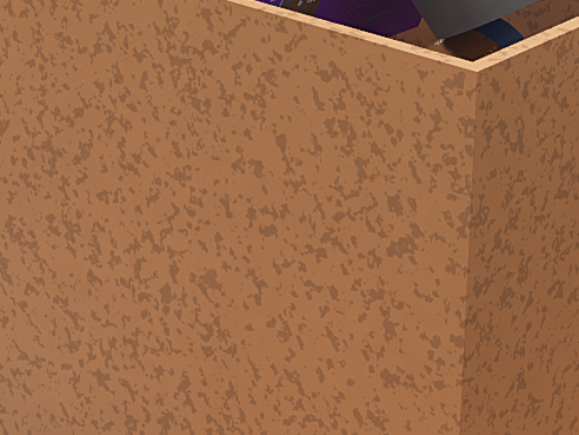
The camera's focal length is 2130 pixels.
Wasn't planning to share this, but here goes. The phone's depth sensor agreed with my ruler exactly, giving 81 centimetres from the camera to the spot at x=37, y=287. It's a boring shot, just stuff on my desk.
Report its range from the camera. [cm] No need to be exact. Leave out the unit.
81

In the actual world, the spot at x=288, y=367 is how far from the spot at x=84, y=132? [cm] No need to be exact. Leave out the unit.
11

